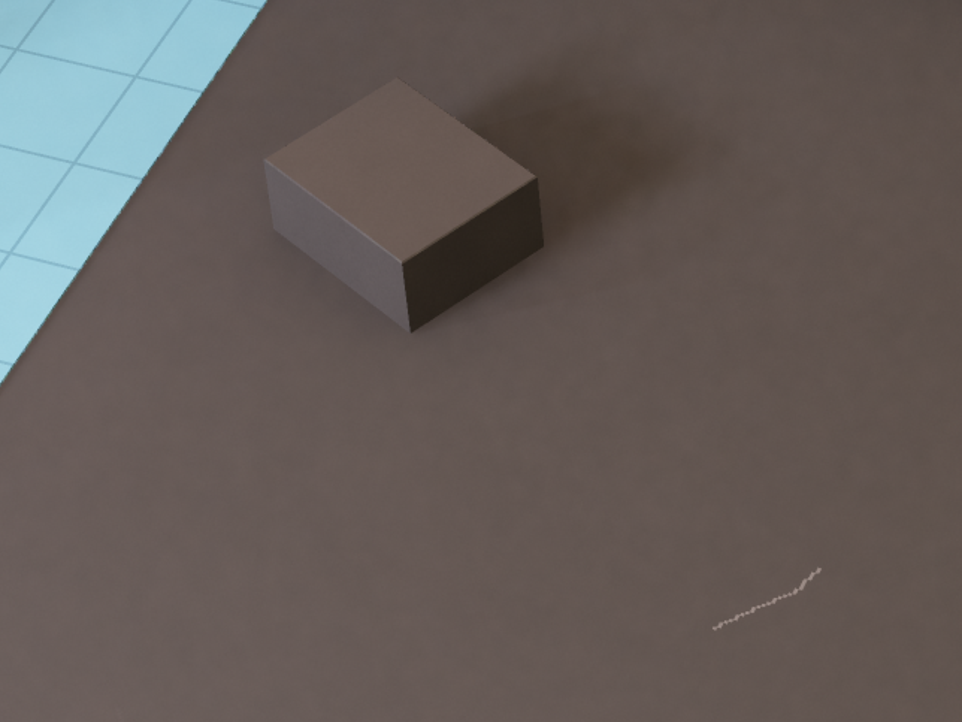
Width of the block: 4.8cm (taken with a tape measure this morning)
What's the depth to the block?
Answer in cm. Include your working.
Real span = 4.8 cm (given)
Endpoints: (311, 130), (499, 275)
Span in the image = √((499 - 311)² + (275 - 130)²) = 237 px
Focal length ≈ 4360 px
Distance = focal length · real span / span in the image = 4360 · 4.8 / 237 = 88.3 cm
